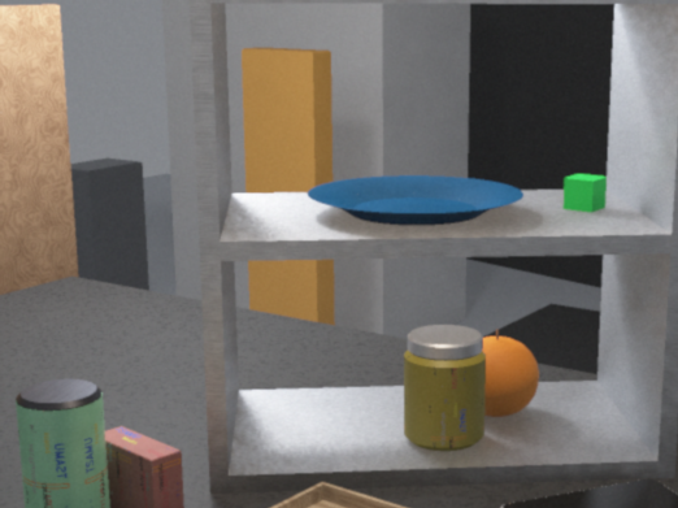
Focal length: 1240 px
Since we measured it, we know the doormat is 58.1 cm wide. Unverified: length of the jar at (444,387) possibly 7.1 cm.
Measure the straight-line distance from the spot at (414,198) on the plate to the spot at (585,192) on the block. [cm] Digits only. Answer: 16.6
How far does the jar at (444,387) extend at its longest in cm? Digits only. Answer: 11.6
